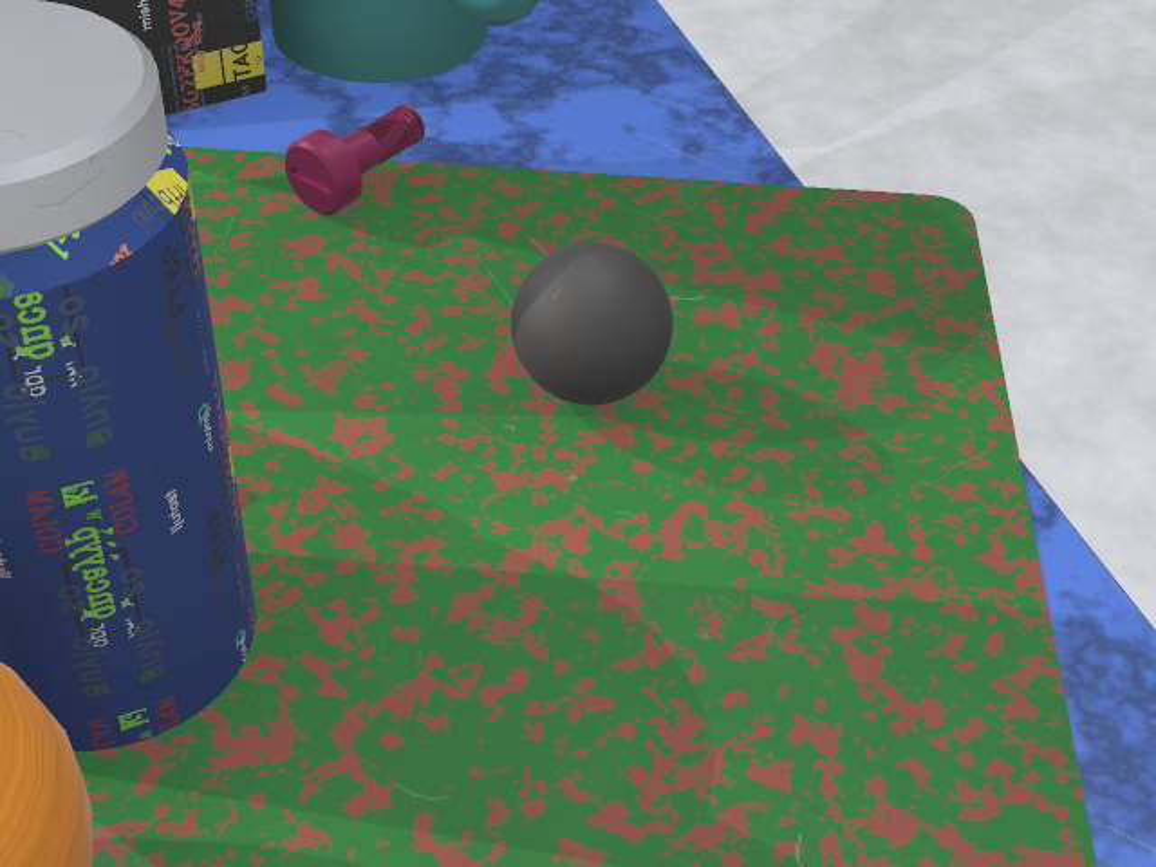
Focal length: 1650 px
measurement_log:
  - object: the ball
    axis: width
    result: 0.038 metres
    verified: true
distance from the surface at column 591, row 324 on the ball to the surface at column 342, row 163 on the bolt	0.109 metres
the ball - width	0.038 metres
